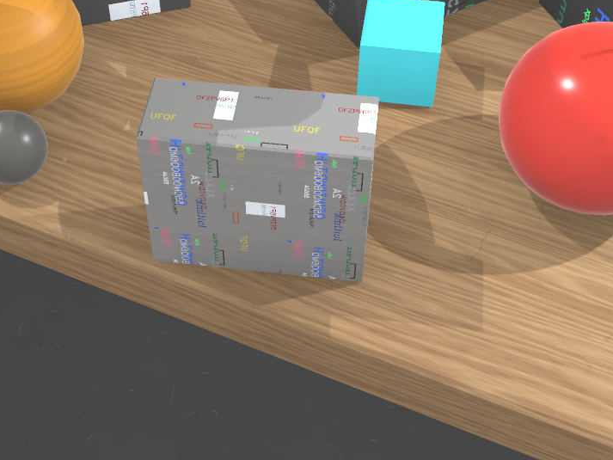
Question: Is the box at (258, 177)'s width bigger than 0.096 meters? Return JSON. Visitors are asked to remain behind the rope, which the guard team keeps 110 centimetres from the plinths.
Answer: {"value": false}

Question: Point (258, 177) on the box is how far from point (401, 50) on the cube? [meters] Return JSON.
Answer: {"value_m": 0.115}

